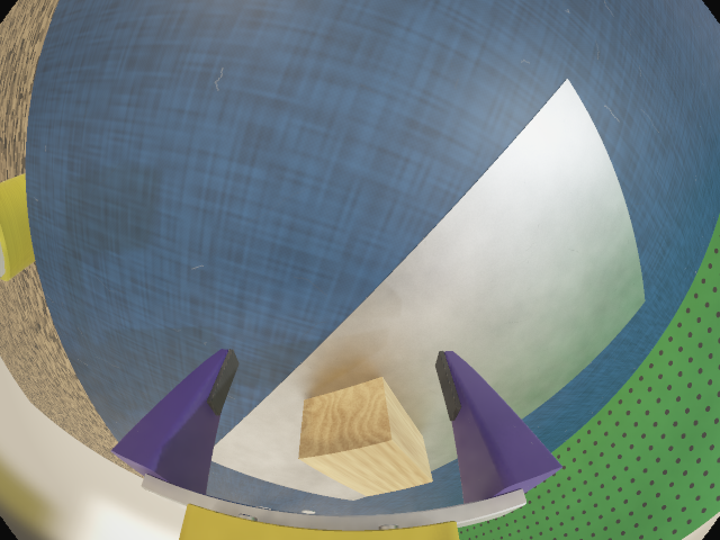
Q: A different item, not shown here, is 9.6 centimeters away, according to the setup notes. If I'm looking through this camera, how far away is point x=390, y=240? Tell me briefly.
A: Estimated at 11.9 centimeters.
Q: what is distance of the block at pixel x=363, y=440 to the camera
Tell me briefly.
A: About 12.6 centimeters.
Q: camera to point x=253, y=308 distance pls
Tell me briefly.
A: It's 13.2 centimeters away.
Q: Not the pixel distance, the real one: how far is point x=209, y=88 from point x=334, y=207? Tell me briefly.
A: Looks like 7.7 centimeters.
